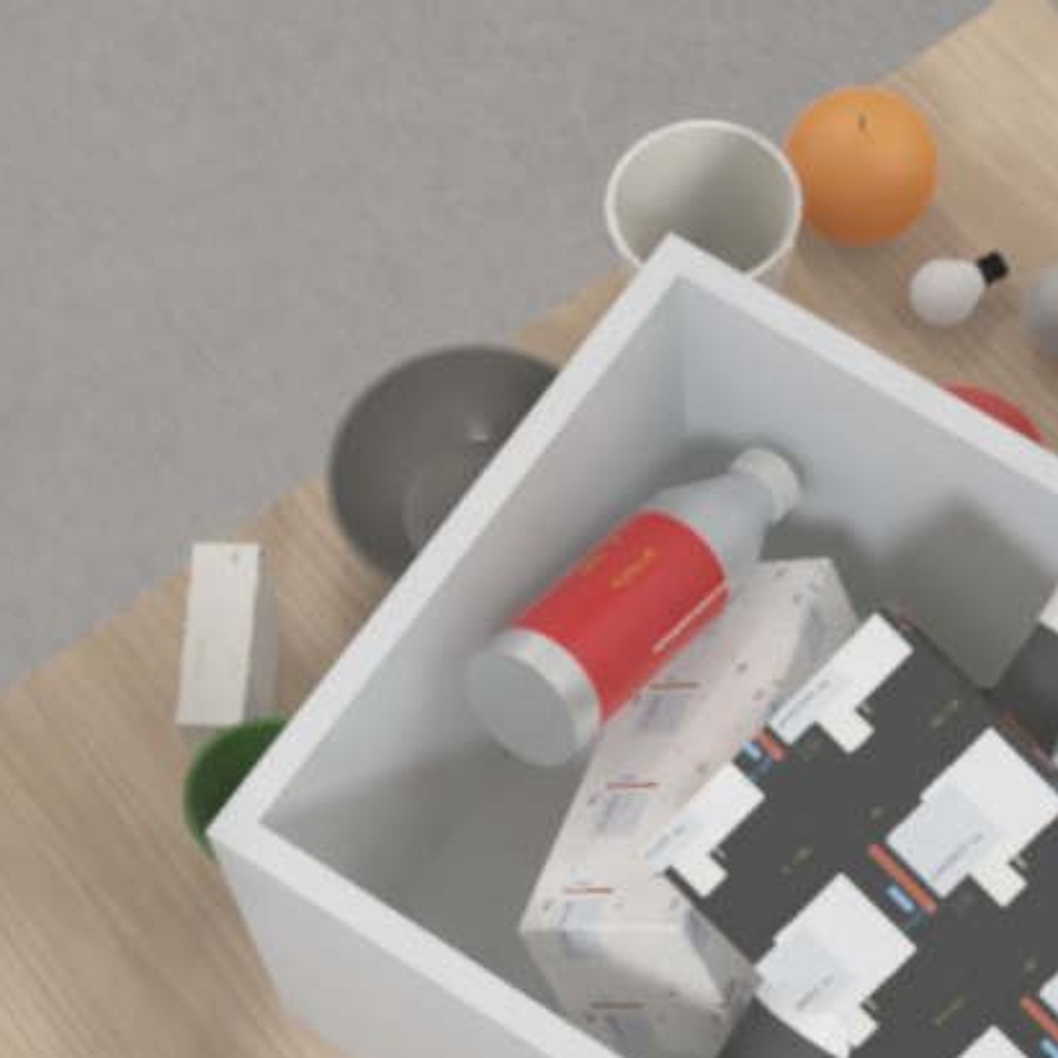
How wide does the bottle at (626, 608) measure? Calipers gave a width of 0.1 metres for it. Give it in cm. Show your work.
True size = 10.0 cm (given)
So the width is 10.0 cm.
